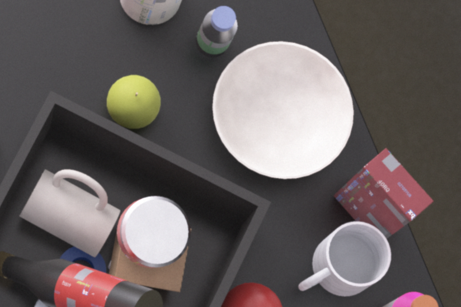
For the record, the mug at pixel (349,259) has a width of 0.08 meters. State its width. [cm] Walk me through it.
Physical size ≈ 8.0 cm (given)
So the width is 8.0 cm.
